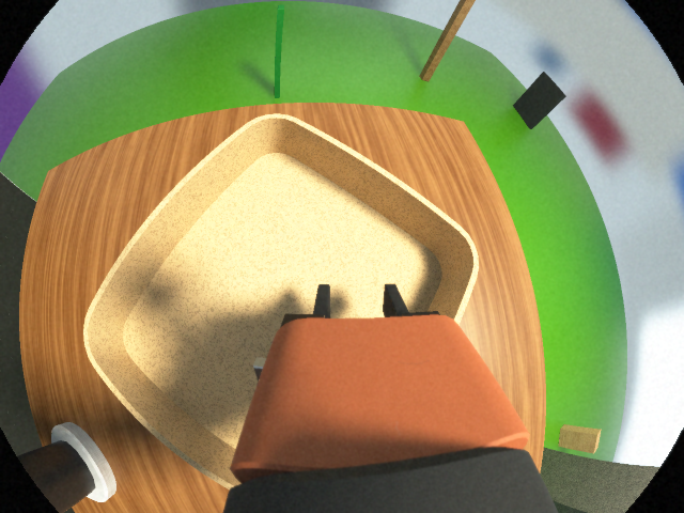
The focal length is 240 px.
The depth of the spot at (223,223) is 6.8 in.
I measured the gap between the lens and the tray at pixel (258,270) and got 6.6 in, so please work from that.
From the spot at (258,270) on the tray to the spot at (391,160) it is 6.7 in.
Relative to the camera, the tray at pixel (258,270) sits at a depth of 6.6 in.
